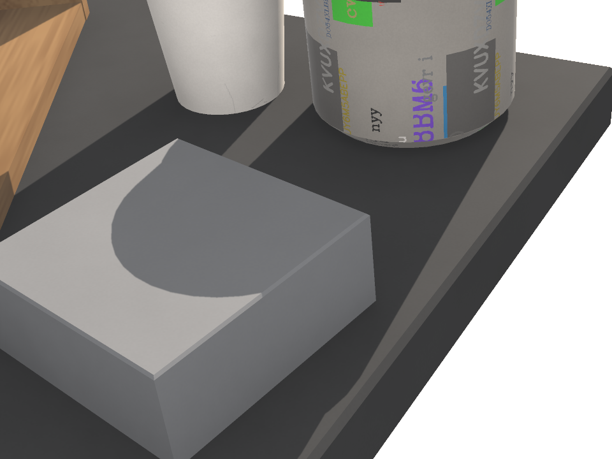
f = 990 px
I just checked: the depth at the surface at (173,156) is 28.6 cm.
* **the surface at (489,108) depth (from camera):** 32.9 cm
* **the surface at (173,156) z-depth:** 28.6 cm
